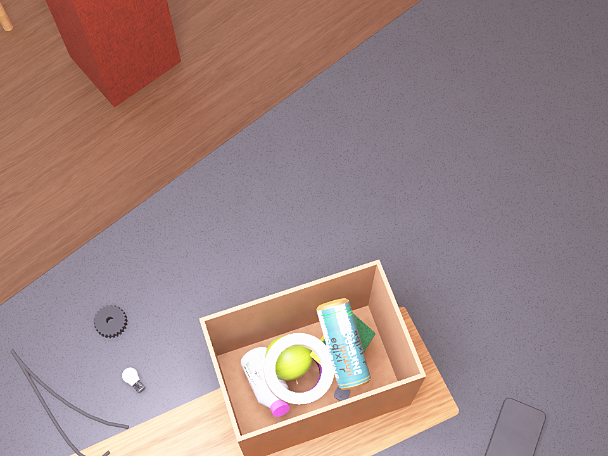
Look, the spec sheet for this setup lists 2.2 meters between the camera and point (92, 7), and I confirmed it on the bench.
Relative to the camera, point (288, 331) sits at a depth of 1.59 meters.
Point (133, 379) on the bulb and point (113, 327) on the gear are 0.11 meters apart.
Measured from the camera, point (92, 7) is 2.2 meters away.
